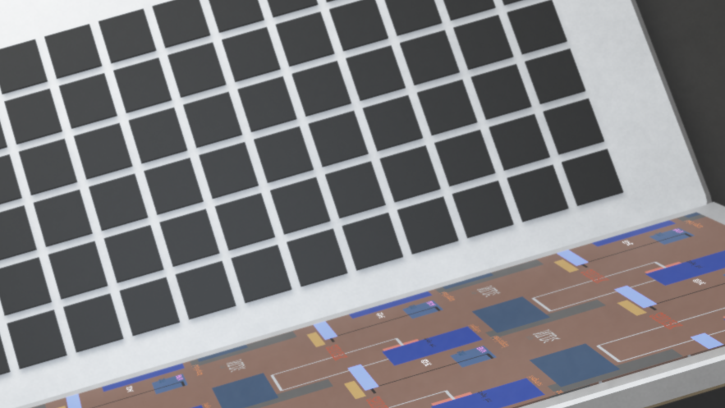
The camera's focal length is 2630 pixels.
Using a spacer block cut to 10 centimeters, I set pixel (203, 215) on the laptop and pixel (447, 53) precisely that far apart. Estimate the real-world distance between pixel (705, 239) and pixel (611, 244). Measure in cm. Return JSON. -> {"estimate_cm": 4.1}
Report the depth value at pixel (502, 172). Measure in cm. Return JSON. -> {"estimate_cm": 87.5}
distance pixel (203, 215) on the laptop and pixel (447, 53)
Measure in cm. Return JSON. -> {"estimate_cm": 10}
